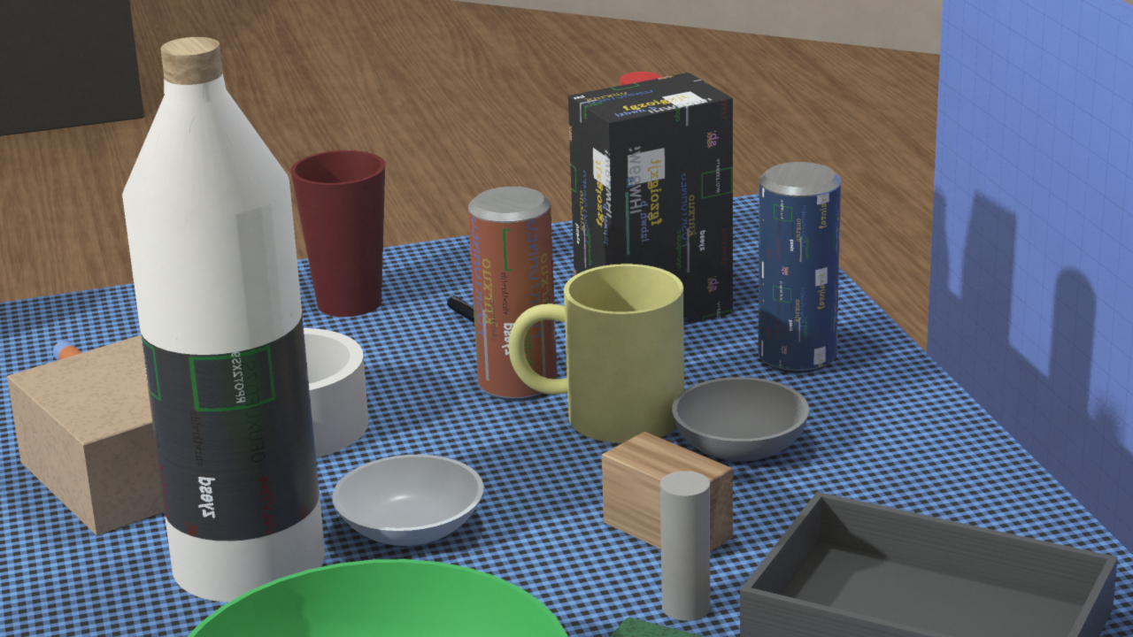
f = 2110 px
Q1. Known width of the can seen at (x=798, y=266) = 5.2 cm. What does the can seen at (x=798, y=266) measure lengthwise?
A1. 14 cm

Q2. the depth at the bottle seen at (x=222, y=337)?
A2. 111.2 cm

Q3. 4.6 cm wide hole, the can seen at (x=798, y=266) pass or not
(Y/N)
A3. N

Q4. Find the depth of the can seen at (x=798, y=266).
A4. 137.5 cm

